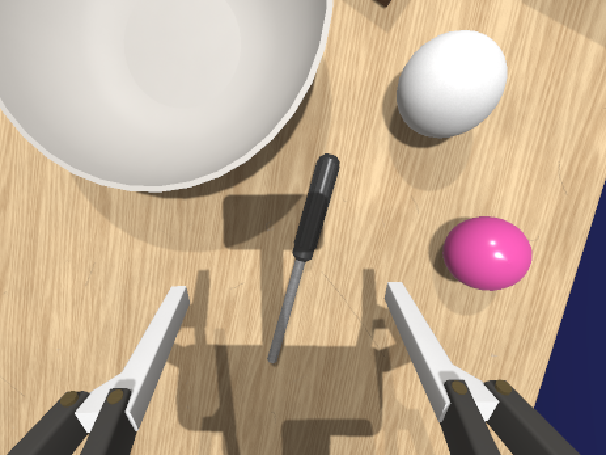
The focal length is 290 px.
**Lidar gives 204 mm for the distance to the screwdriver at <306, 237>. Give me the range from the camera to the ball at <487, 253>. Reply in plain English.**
The ball at <487, 253> is at a depth of 171 mm.

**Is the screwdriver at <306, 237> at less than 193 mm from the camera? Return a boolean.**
false

